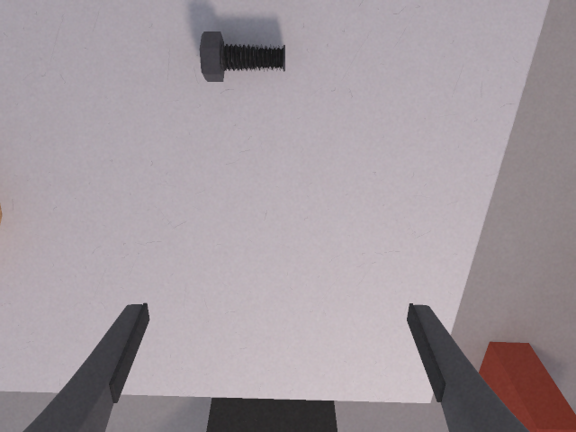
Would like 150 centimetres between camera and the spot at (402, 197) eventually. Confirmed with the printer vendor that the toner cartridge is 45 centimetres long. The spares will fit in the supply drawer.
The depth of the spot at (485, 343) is 167 centimetres.
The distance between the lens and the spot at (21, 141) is 39 centimetres.
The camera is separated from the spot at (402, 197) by 42 centimetres.
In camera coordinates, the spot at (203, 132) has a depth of 39 centimetres.
